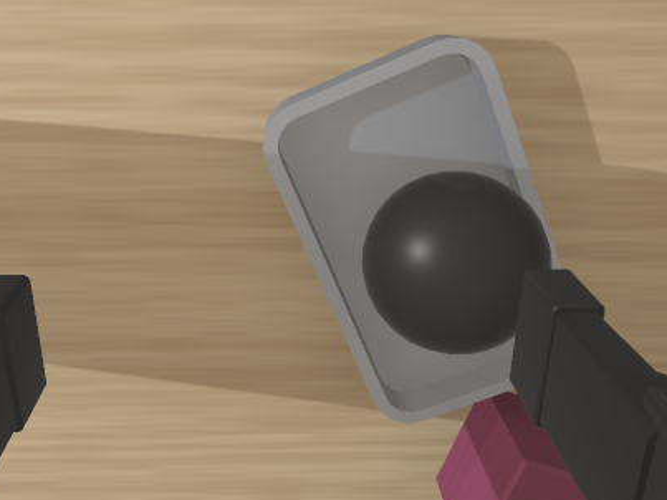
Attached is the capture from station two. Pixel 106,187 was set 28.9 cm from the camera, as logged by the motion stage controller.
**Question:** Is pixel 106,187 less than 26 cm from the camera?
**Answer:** nope

